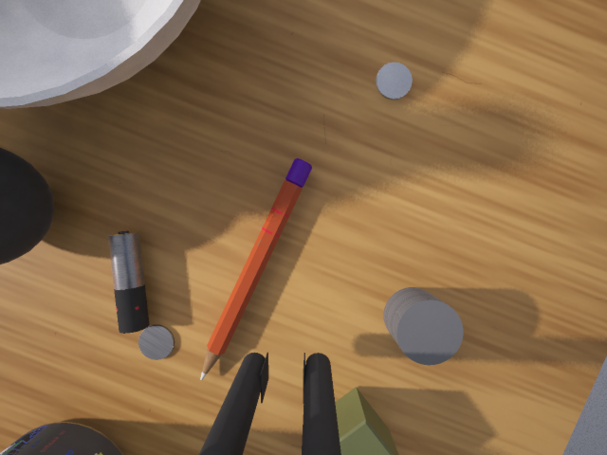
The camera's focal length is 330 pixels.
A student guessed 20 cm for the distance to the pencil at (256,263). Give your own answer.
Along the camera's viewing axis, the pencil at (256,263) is 17 cm out.
